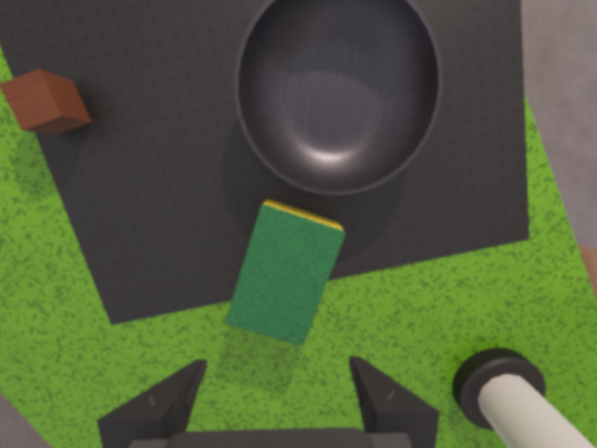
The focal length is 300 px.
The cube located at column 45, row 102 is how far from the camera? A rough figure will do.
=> 23 centimetres
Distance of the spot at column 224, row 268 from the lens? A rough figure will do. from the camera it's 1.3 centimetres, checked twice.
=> I think there's been a mix-up: it looks like 30 centimetres, not 1.3 centimetres.
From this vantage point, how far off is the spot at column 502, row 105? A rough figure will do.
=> 27 centimetres
